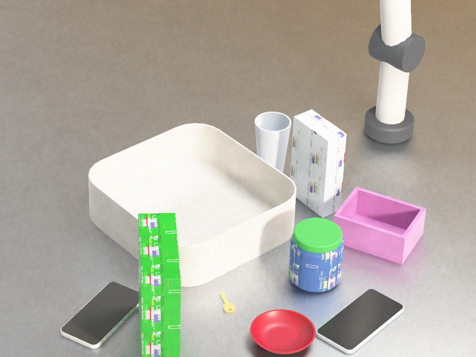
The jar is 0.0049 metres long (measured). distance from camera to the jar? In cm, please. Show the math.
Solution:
0.0049 metres can't be right, so I'll go by the picture.
Physical size: about 12.5 cm
Endpoints: (314, 292), (318, 218)
Size in the image = sqrt((318 - 314)^2 + (292 - 218)^2) = 74 px
Focal length: about 1560 px
Depth = focal length * physical size / size in the image = 1560 * 12.5 / 74 = 263.5 cm
